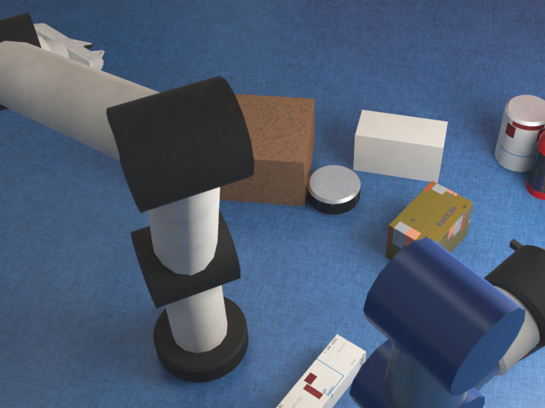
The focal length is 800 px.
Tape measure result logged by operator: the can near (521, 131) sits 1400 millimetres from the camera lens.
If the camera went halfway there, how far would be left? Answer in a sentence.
That comes to 700 millimetres.
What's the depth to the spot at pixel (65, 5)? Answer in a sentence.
The depth is 1902 millimetres.
